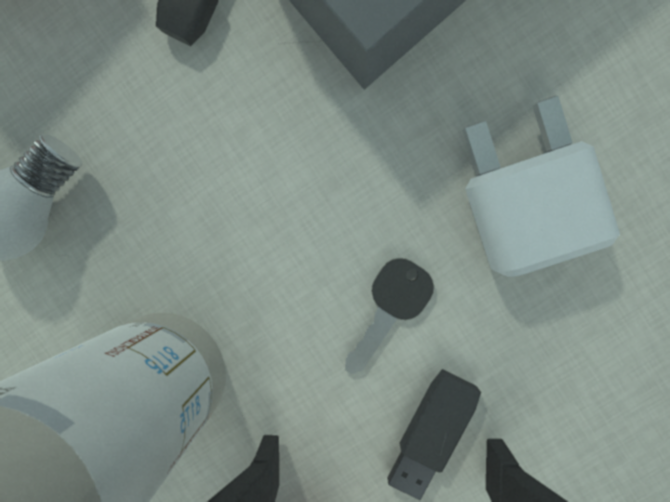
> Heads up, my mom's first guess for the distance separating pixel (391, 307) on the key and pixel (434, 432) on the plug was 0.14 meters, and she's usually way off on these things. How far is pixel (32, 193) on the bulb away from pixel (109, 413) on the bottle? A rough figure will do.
About 0.08 meters.
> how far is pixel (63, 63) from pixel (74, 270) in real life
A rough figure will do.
About 0.07 meters.
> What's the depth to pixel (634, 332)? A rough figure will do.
About 0.15 meters.
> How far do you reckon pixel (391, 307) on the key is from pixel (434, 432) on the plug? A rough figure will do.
About 0.04 meters.
